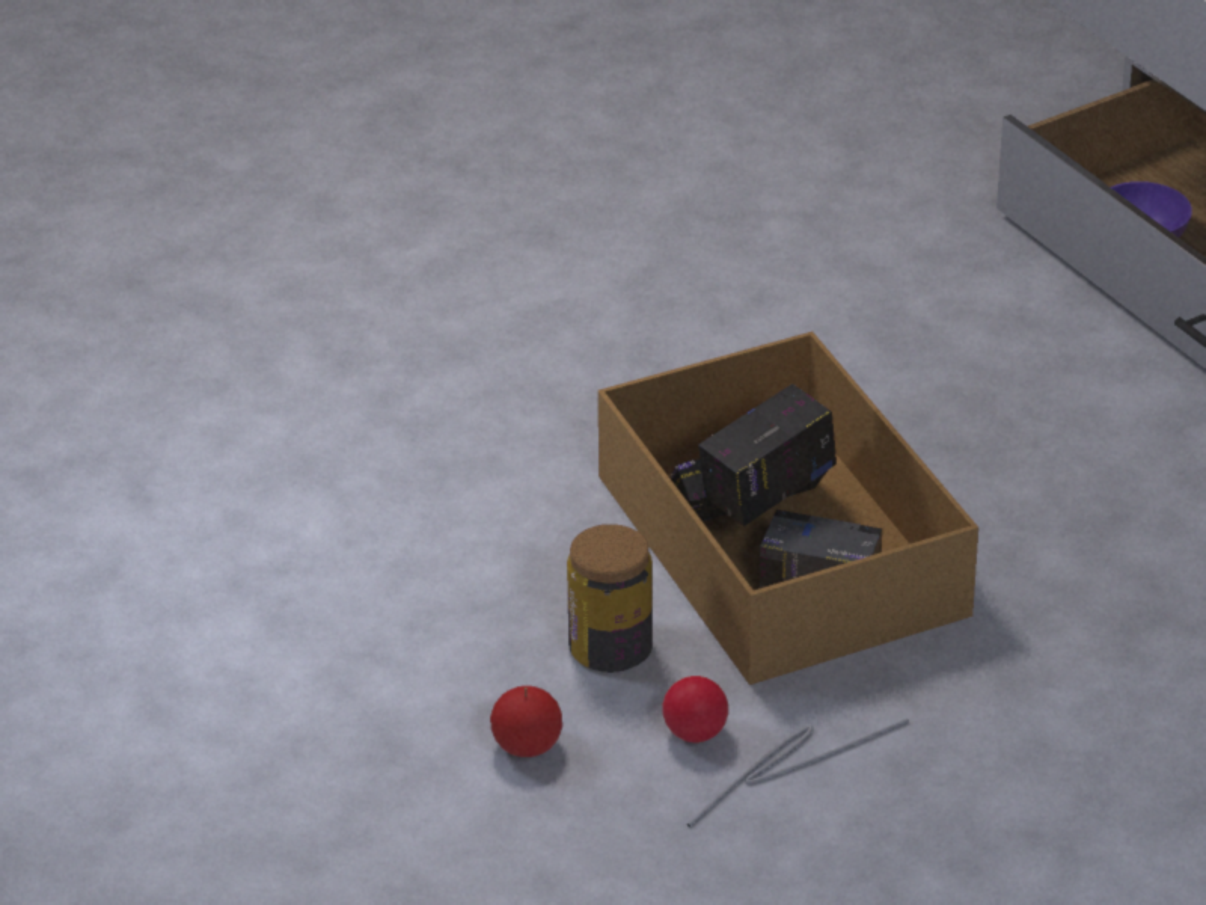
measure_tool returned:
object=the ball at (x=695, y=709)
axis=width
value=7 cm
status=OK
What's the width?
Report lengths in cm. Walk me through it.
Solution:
True span ≈ 7.0 cm (your figure)
No estimate is needed, so the answer is 7.0 cm.
